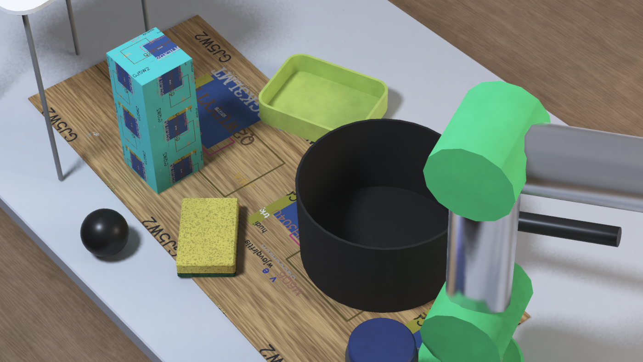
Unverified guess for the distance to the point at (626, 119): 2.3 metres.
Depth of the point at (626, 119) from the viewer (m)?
roughly 2.66 metres
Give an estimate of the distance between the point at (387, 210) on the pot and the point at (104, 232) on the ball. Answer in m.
roughly 0.34 metres
